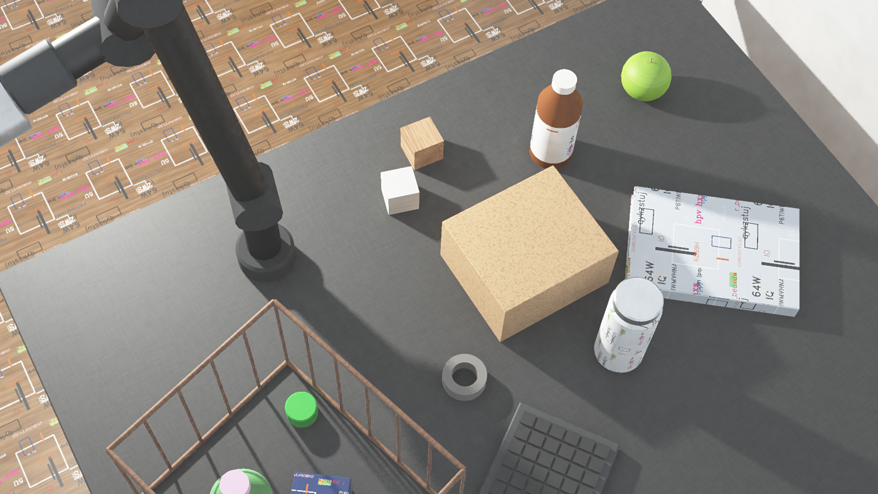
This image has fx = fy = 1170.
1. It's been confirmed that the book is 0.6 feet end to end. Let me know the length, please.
0.6 feet
